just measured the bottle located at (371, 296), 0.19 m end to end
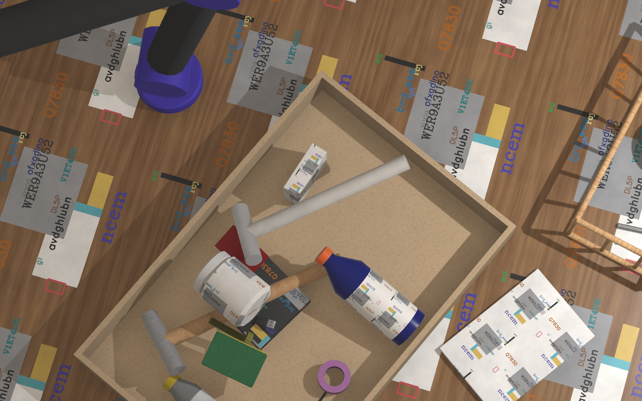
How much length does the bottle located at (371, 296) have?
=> 0.19 m.
